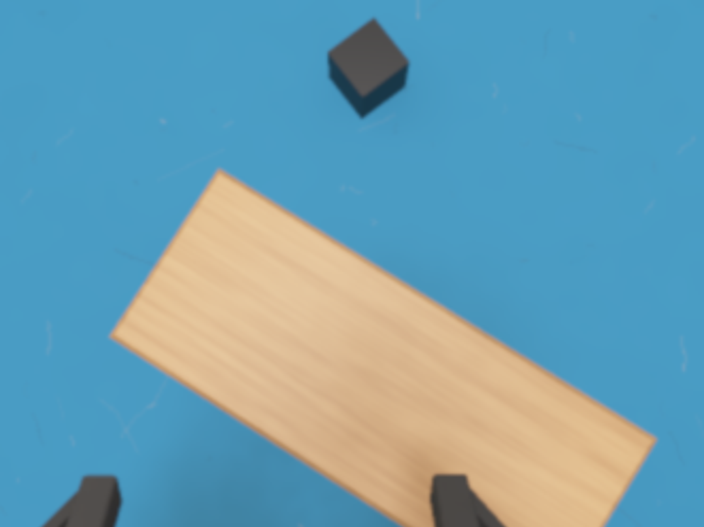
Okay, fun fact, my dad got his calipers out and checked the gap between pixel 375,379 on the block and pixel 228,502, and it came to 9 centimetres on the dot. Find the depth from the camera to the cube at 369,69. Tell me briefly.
The camera is 22.8 centimetres from the cube at 369,69.

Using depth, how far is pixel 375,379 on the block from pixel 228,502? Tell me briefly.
Straight line: 9 centimetres.

